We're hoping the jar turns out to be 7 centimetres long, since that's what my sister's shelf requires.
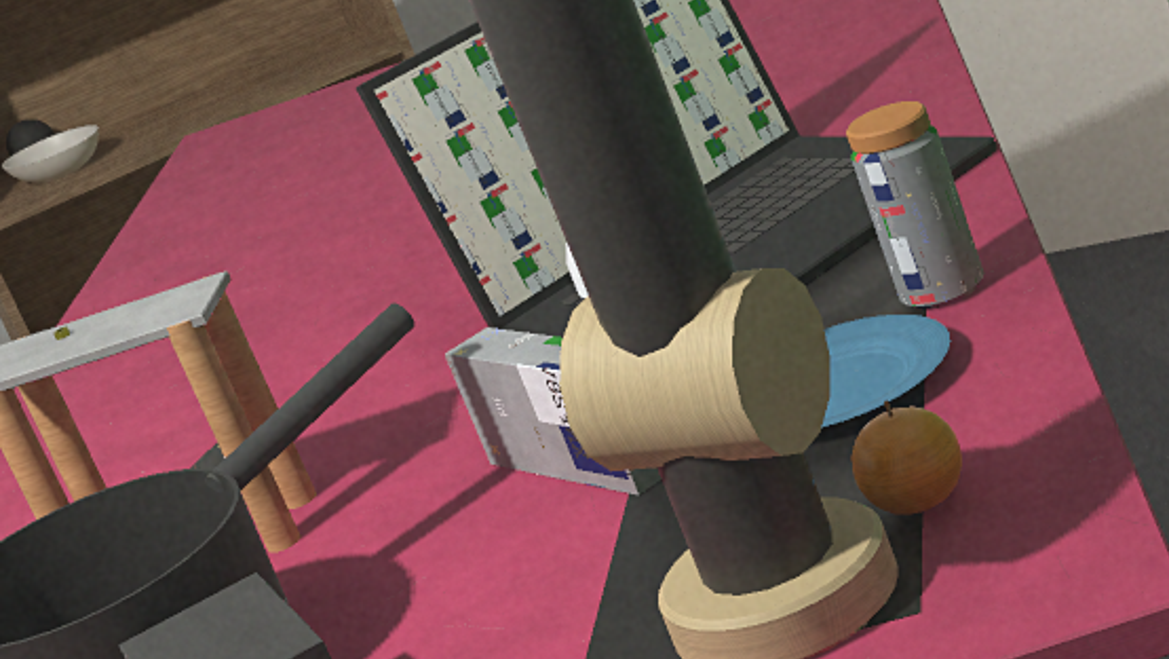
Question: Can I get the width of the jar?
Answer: That'd be about 6 centimetres.

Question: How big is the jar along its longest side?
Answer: around 14 centimetres

